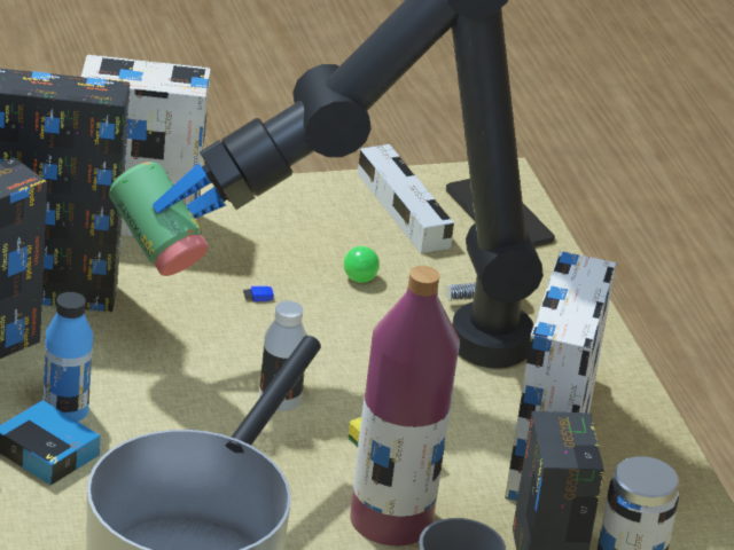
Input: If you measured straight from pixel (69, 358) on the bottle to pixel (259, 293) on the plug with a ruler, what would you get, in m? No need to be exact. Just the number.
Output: 0.3
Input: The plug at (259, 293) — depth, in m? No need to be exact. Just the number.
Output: 3.2
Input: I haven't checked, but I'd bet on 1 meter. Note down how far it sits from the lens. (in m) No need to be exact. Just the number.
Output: 3.2
